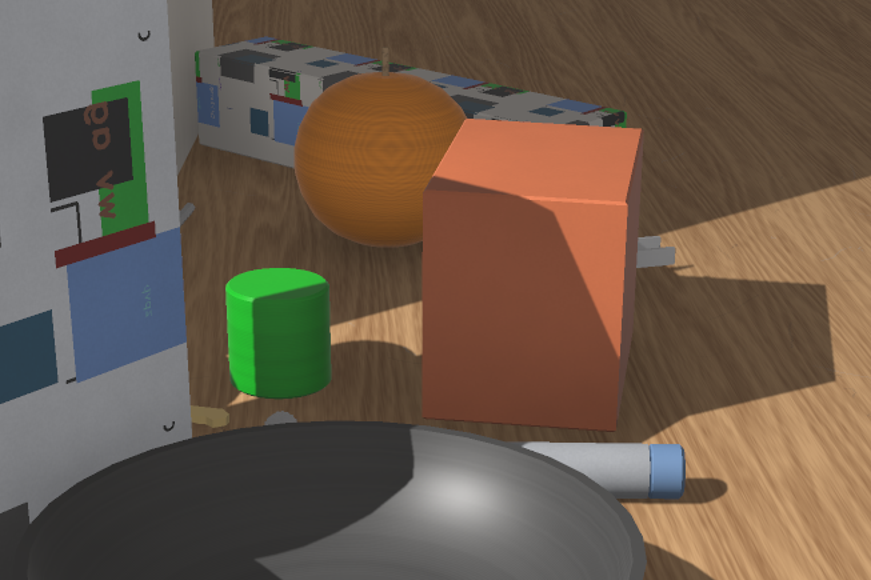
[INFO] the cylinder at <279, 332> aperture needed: 0.03 m
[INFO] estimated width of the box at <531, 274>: 0.062 m
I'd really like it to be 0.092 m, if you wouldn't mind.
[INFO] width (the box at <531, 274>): 0.062 m
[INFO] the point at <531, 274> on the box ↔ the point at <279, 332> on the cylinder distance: 0.08 m
